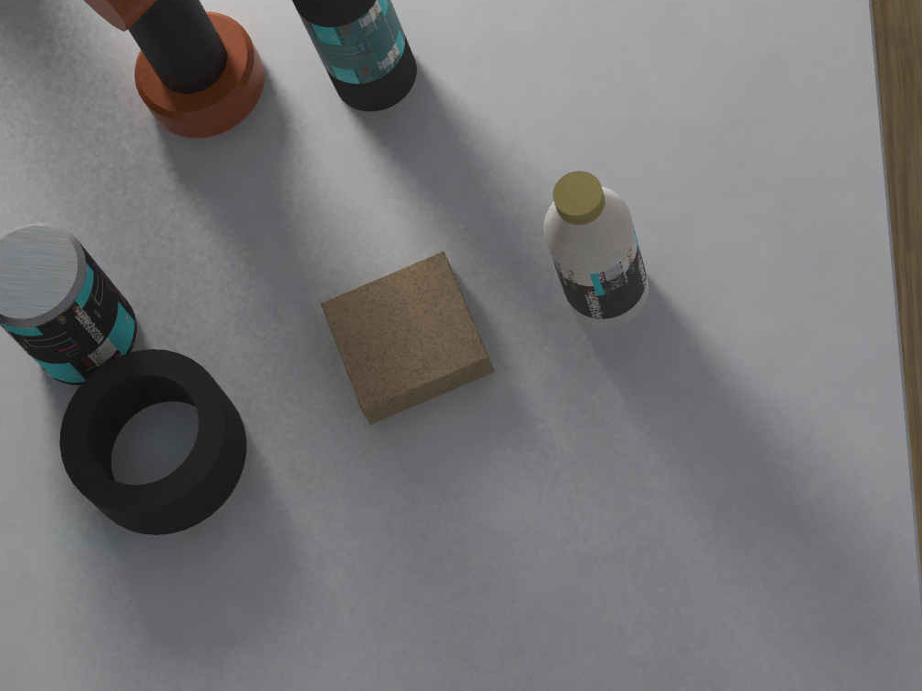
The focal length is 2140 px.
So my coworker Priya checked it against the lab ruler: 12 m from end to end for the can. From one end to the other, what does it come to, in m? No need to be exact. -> I think there's been a mix-up: it looks like 0.1 m, not 12 m.
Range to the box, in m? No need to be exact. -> around 1.4 m
